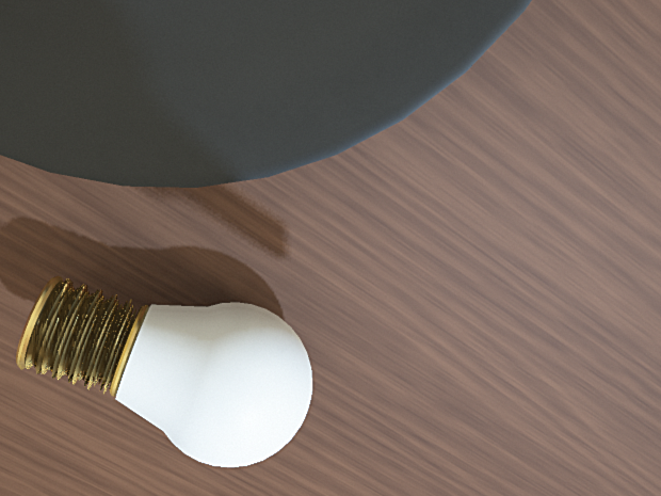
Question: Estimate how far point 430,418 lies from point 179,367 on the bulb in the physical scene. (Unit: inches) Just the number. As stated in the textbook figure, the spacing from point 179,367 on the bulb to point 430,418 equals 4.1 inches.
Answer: 4.1

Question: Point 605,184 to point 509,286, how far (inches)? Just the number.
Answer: 1.7

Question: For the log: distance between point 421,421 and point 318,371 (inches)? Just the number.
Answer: 1.8

